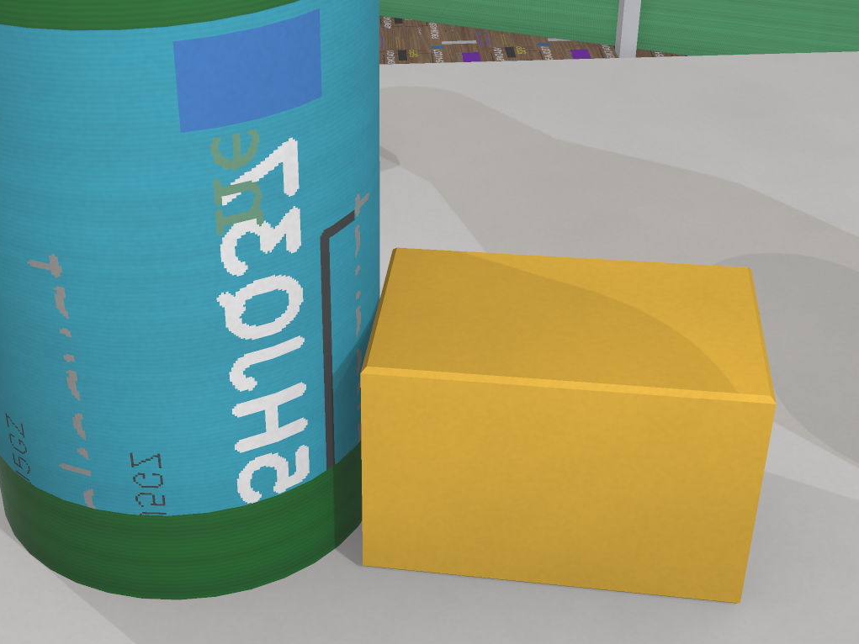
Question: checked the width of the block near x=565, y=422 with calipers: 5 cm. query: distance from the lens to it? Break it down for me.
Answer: Physical span ≈ 5.0 cm (from the question)
Endpoints: (361, 397), (769, 438)
Span in pixels = √((769 - 361)² + (438 - 397)²) = 410 px
Focal length ≈ 1390 px
Distance = focal length · physical span / span in pixels = 1390 · 5.0 / 410 = 17.0 cm
